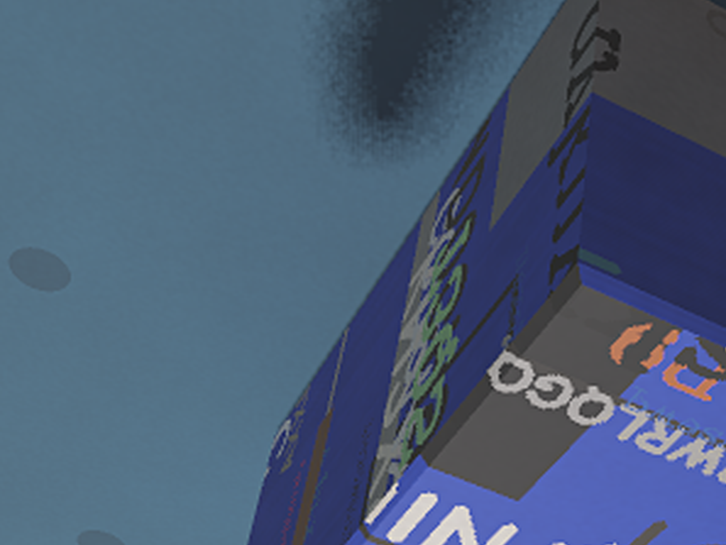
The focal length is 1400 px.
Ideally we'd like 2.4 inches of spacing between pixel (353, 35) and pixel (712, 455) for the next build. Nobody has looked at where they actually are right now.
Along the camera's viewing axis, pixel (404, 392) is 4.4 inches out.
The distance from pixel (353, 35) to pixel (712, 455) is 1.9 inches.
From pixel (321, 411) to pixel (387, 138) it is 1.2 inches.
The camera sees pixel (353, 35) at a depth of 4.7 inches.
